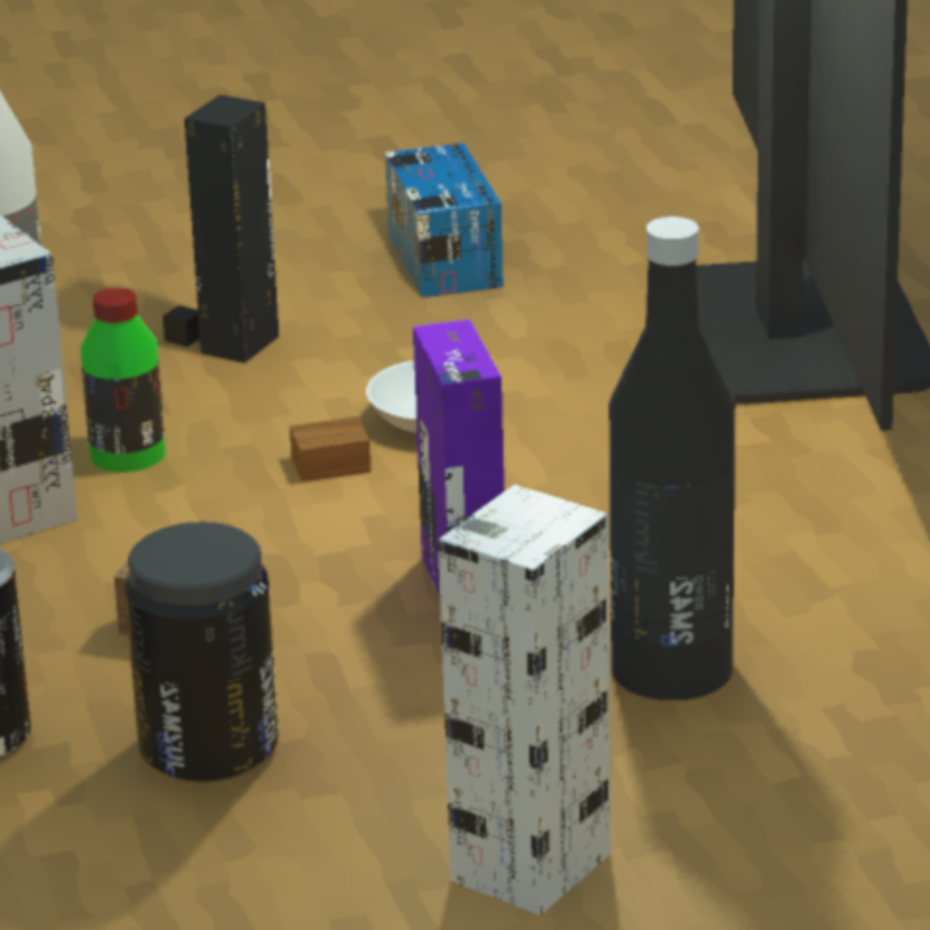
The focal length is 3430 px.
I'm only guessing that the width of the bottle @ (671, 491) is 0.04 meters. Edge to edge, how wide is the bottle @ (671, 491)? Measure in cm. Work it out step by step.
Depth ≈ 204.4 cm
Endpoints: (609, 459), (735, 459)
Span in the image = 735 − 609 = 126 px
Real span = depth × span in the image / focal length = 204.4 × 126 / 3430 = 7.5 cm
